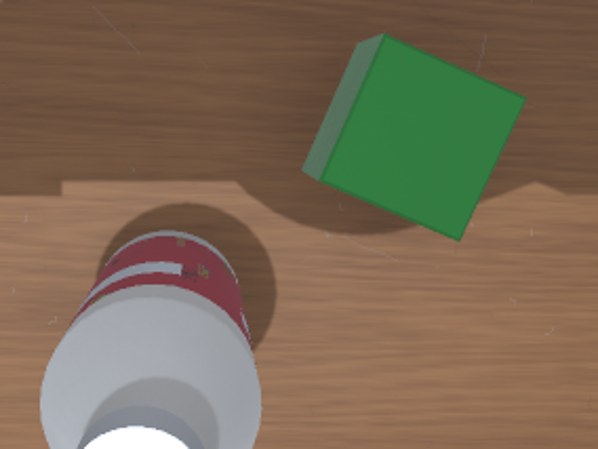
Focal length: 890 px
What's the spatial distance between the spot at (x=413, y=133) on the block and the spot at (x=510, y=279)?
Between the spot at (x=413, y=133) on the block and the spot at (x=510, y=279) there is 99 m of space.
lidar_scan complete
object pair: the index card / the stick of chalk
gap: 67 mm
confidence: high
I think there's been a mix-up: it looks like 99 mm, not 99 m.
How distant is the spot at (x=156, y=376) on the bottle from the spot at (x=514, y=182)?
210 mm
